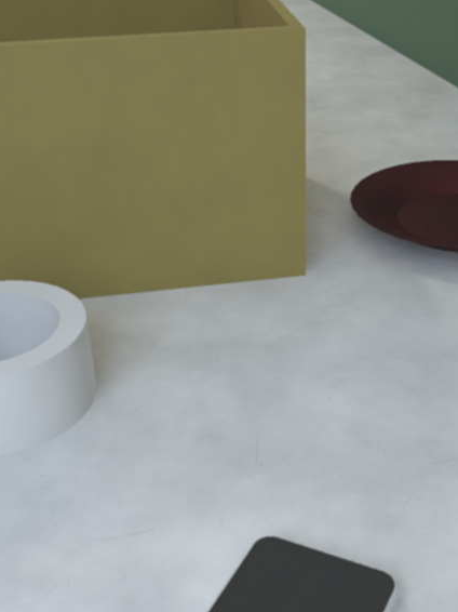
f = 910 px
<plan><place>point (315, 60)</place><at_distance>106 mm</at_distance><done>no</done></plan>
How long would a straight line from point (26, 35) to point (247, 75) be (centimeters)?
29.3 cm.
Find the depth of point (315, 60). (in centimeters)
112.5 cm.
